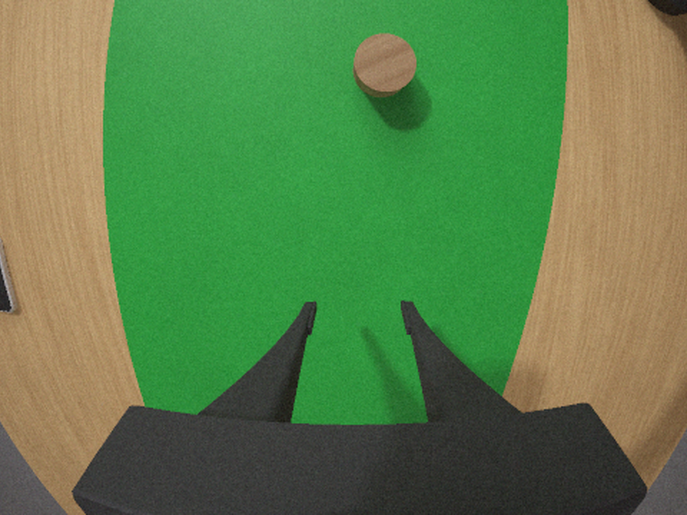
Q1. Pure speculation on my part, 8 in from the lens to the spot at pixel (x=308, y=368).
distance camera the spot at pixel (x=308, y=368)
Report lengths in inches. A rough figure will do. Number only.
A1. 10

